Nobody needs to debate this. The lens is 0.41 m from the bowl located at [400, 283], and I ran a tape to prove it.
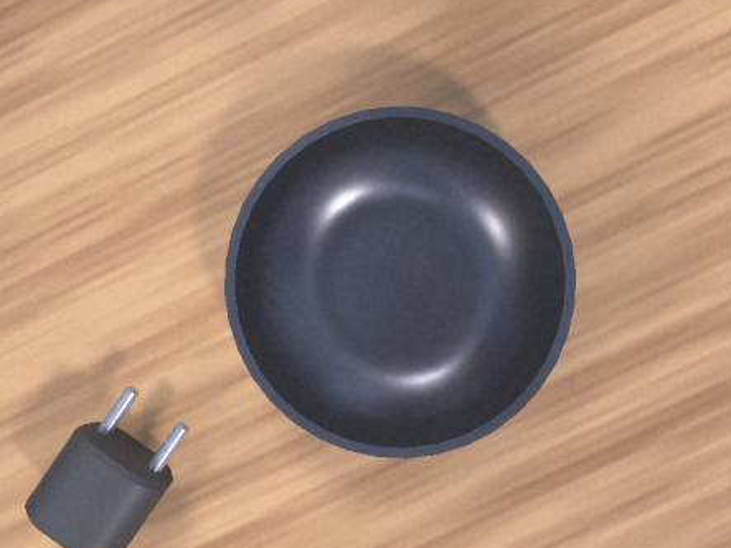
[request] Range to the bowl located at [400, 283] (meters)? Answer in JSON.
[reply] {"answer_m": 0.41}
